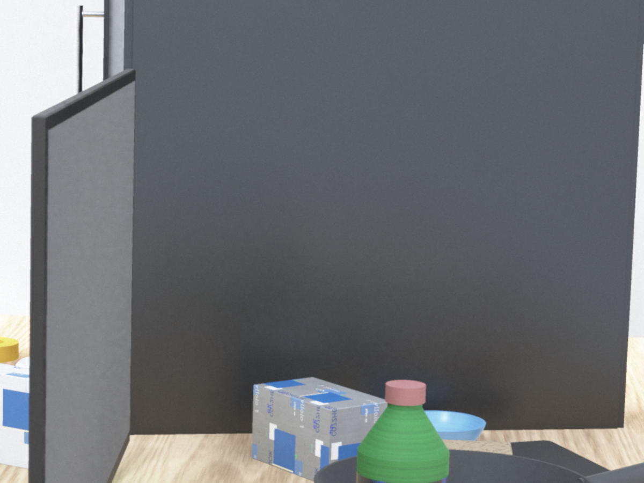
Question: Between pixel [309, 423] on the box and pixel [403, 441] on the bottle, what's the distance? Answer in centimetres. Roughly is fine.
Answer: Just about 38 centimeters.

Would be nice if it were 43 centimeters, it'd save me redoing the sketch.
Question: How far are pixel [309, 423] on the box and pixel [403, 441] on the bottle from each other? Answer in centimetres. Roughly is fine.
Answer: Roughly 38 centimeters.

